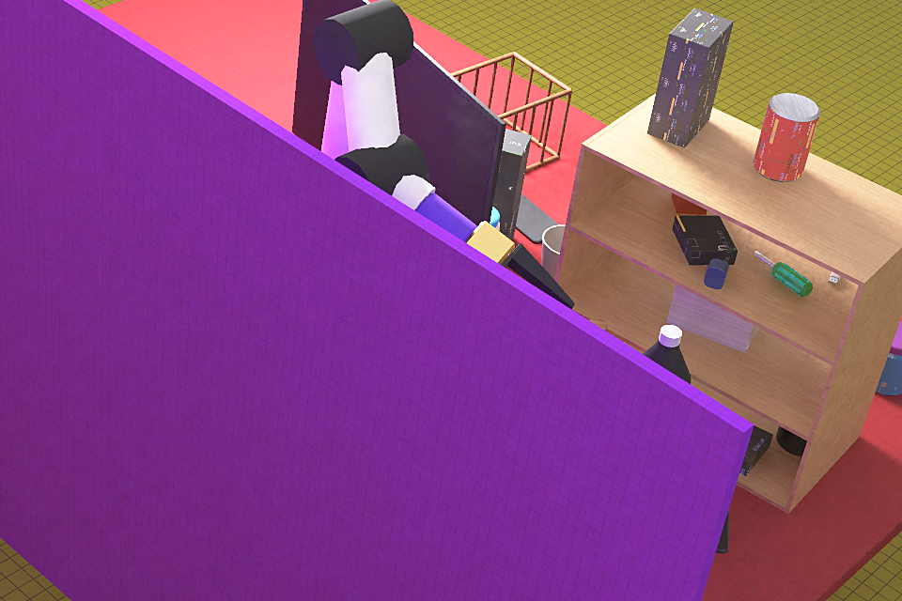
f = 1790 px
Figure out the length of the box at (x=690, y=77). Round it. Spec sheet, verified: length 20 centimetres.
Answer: 20 centimetres.
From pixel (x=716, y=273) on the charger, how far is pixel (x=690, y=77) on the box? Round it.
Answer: 29 centimetres.
